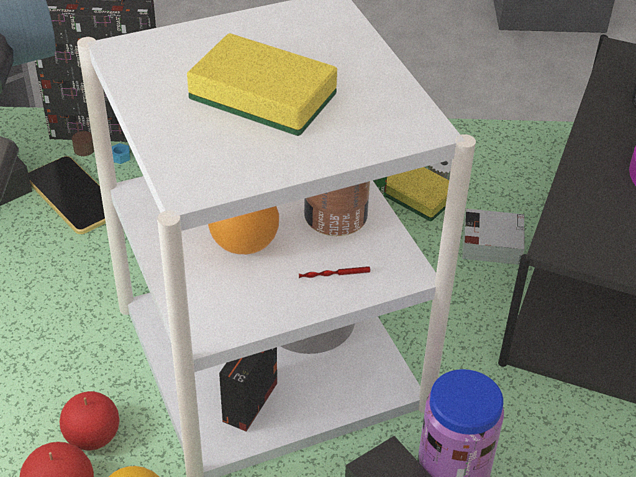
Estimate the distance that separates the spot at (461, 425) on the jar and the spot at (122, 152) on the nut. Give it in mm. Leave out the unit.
707
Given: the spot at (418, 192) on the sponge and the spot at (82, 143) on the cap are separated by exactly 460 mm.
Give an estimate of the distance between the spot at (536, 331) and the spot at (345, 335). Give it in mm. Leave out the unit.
226
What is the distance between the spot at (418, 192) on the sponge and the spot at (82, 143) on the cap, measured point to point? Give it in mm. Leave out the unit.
460
